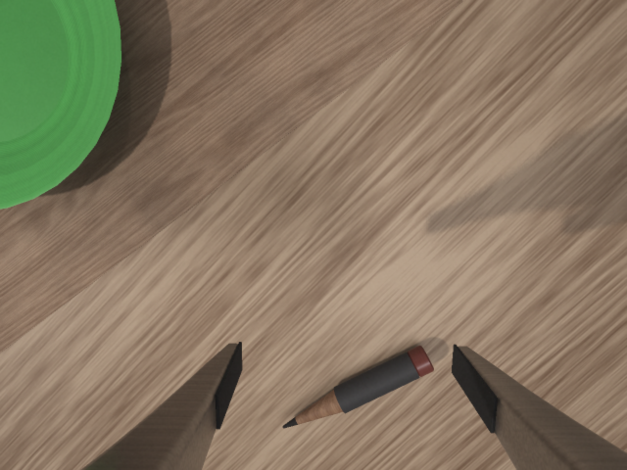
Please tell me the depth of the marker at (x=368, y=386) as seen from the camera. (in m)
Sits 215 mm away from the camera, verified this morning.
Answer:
0.215 m
